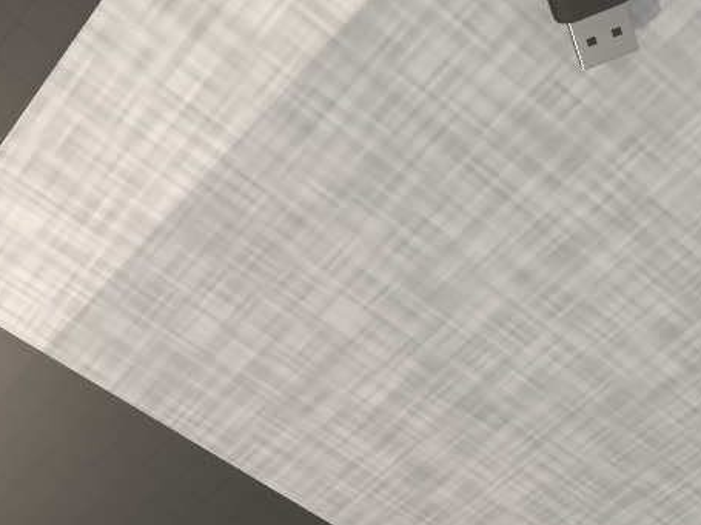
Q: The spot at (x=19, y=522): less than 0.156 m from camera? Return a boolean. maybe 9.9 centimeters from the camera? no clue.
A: false
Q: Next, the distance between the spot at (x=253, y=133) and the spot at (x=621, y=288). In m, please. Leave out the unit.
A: 0.1
